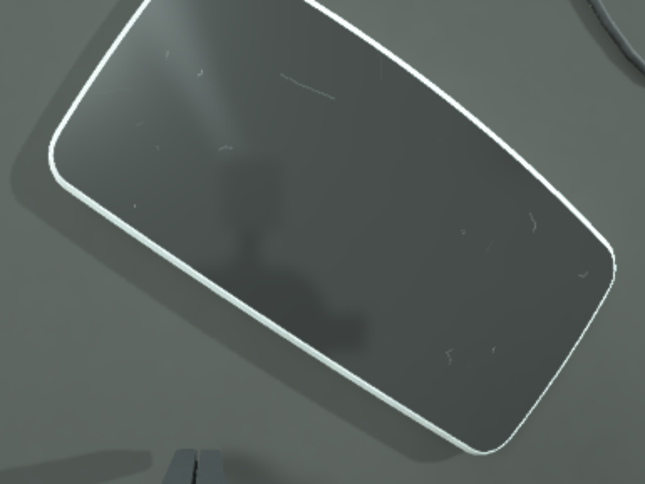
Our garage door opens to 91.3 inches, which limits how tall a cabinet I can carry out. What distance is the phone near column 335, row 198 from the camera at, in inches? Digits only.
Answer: 4.6
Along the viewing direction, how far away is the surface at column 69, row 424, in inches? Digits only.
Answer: 4.7
